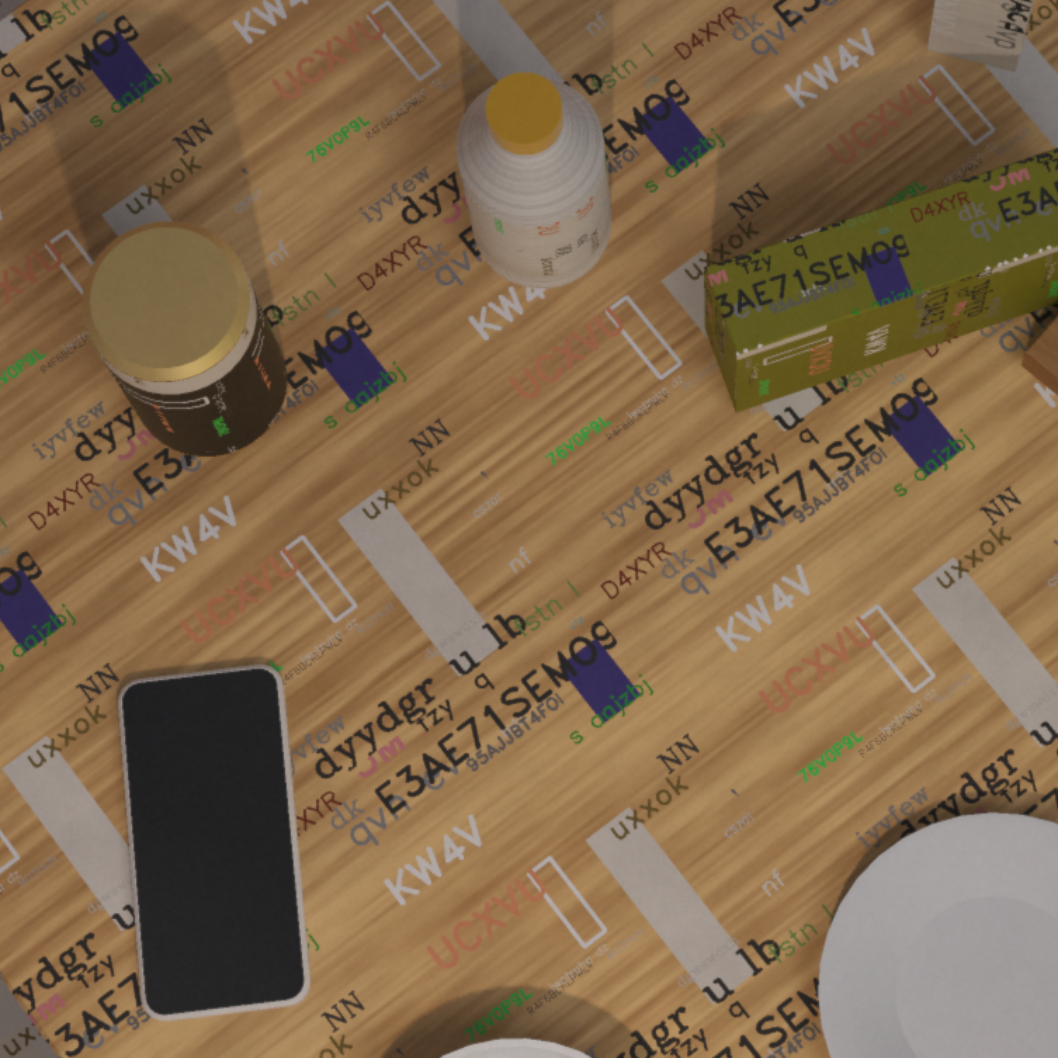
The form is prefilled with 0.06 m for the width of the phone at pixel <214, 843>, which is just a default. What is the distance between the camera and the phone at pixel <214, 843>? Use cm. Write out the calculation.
Actual size: about 6.8 cm
Opposite edges: (130, 850), (297, 835)
Size in pixels = sqrt((297 - 130)^2 + (850 - 835)^2) = 168 px
Focal length: about 3290 px
Distance = focal length * actual size / size in pixels = 3290 * 6.8 / 168 = 133.2 cm
